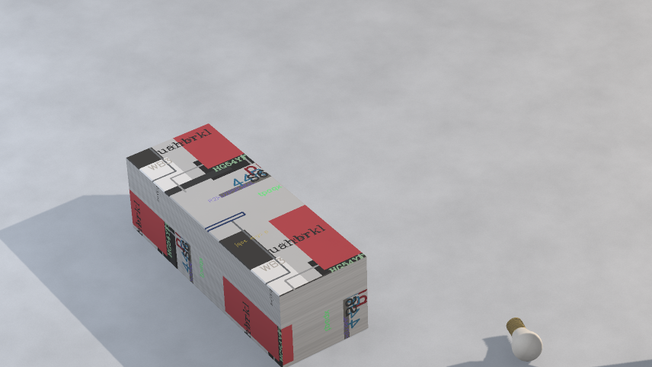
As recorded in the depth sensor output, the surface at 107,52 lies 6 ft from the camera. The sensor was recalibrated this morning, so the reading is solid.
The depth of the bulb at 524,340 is 4.9 ft.
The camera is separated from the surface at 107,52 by 6 ft.
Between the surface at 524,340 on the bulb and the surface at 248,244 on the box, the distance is 0.7 ft.
